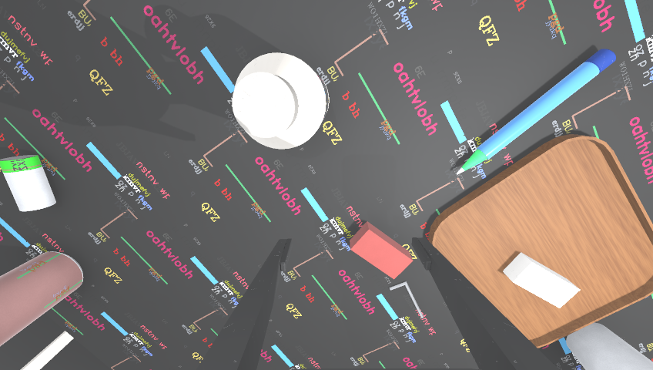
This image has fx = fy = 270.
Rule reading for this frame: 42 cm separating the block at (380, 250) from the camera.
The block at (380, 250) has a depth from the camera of 42 cm.
